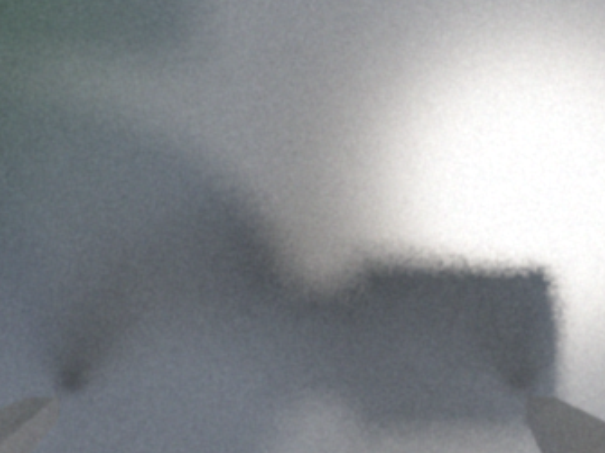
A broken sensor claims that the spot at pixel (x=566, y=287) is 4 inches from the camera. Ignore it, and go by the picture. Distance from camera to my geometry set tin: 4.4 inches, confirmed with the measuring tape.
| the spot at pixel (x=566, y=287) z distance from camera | 4.6 inches |
